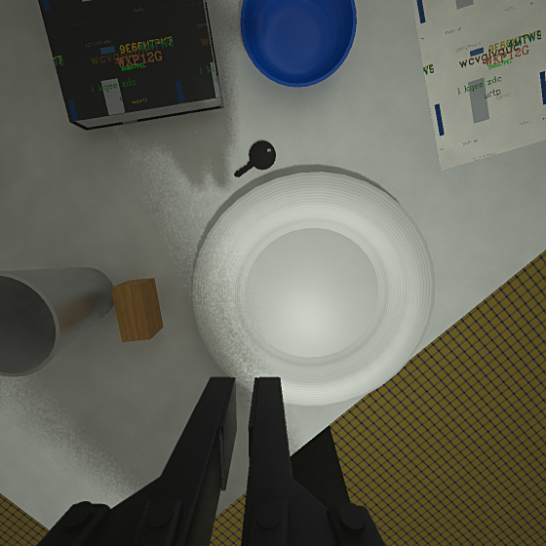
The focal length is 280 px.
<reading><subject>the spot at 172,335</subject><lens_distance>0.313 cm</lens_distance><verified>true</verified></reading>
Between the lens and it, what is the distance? 0.313 cm can't be right. It looks like about 0.313 metres.
